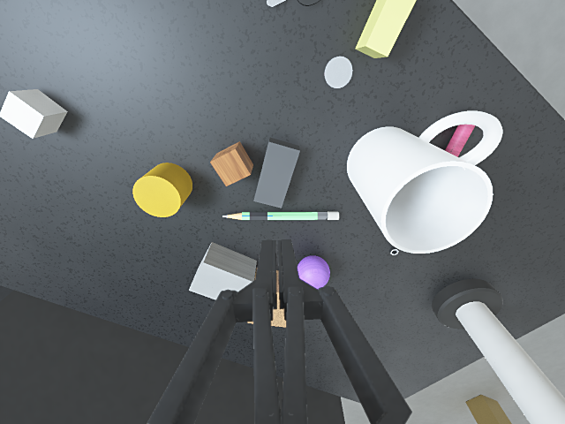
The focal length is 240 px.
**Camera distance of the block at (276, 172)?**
248 millimeters

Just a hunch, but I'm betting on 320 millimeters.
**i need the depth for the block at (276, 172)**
248 millimeters

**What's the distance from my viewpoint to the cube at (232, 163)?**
233 millimeters

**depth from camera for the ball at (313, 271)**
293 millimeters

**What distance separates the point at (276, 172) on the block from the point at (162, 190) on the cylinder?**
113 millimeters

